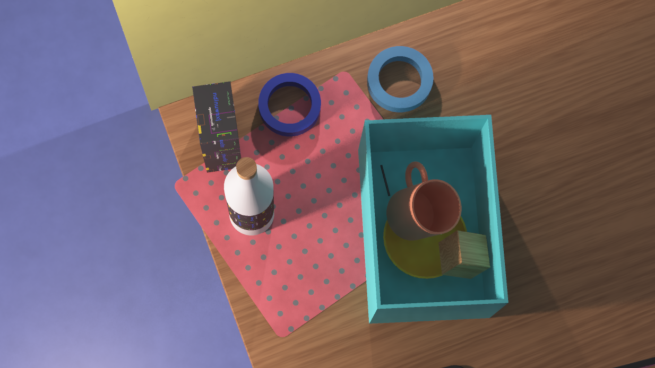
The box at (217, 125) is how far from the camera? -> 6.1 ft
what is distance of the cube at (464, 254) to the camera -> 6.1 ft
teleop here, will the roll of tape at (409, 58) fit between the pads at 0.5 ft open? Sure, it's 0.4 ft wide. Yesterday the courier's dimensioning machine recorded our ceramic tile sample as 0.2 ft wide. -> yep
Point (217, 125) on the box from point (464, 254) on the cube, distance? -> 1.6 ft
